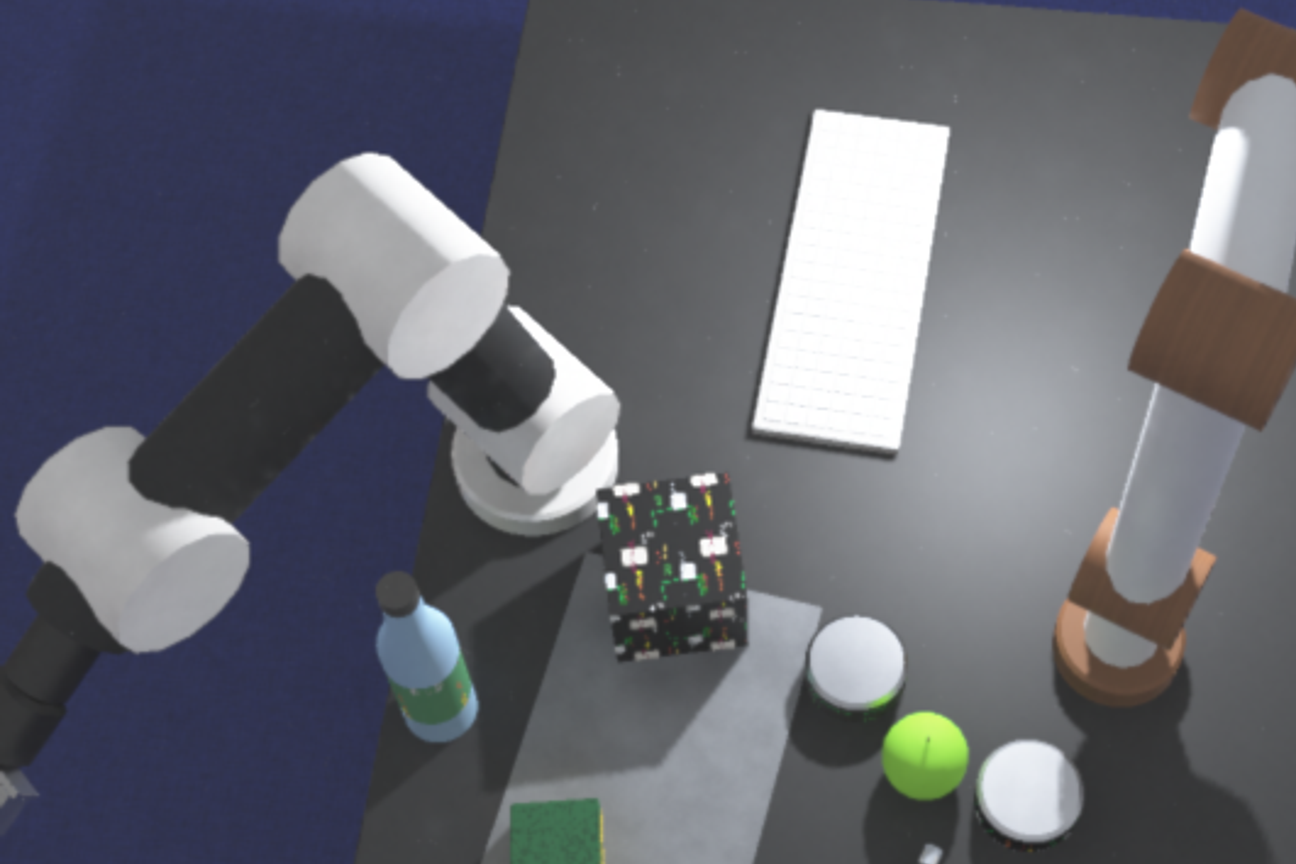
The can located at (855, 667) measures 0.08 metres across.
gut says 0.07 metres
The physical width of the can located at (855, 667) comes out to 0.08 metres.
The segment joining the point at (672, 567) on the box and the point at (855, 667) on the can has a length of 0.17 metres.
